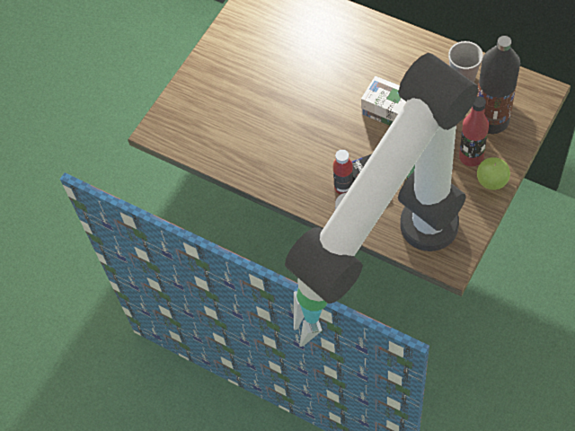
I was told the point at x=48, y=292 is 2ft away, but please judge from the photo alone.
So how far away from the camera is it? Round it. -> Roughly 11ft.
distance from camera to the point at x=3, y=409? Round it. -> That's 11ft.
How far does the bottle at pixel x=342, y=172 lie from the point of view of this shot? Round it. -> Somewhere near 8ft.
